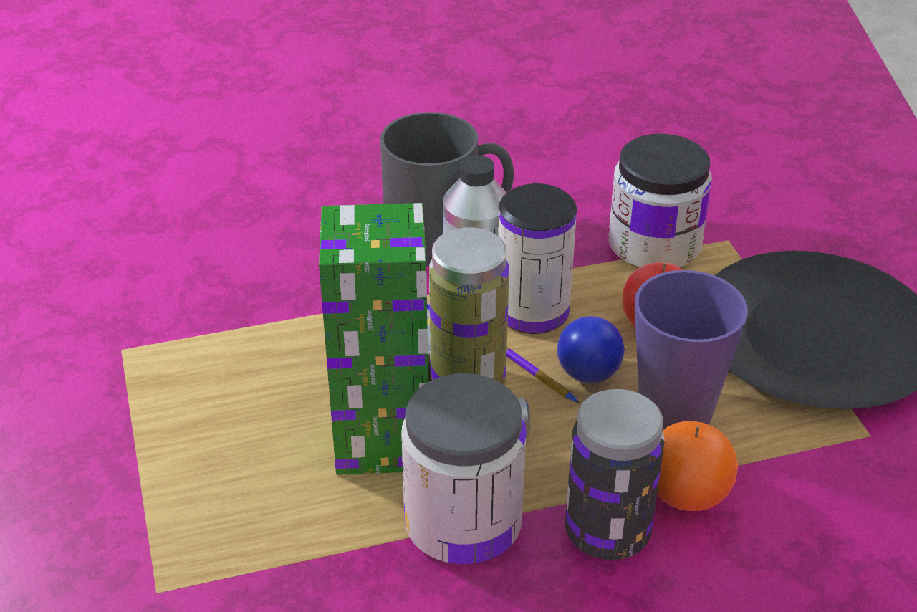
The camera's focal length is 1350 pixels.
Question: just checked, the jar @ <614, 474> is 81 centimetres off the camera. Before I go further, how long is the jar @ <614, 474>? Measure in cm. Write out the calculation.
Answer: Depth = 81.0 cm (given)
Edge pixels: (601, 558), (625, 389)
Span in the image = sqrt((625 - 601)**2 + (558 - 389)**2) = 171 px
Physical span = depth * span in the image / focal length = 81.0 * 171 / 1350 = 10.3 cm
